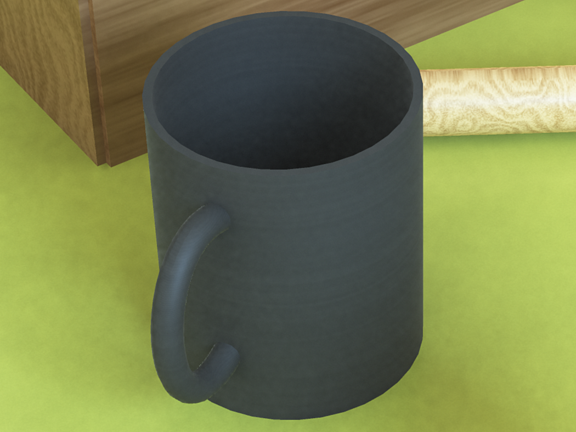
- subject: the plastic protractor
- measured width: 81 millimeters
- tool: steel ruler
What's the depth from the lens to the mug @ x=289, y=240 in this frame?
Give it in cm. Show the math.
Actual size ≈ 8.5 cm
Opposite edges: (154, 215), (422, 215)
Apparent size = 422 − 154 = 268 px
Focal length ≈ 2220 px
Distance = focal length × actual size ÷ apparent size = 2220 × 8.5 ÷ 268 = 70.4 cm
